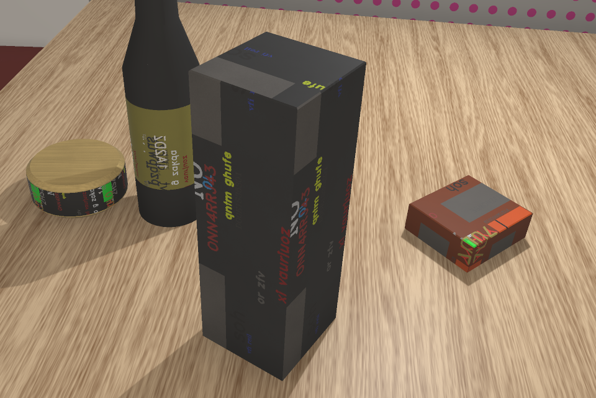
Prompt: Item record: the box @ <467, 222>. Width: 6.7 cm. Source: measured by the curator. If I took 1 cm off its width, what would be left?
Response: 5.7 cm

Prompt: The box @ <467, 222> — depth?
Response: 45.6 cm

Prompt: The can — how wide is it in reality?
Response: 6.9 cm

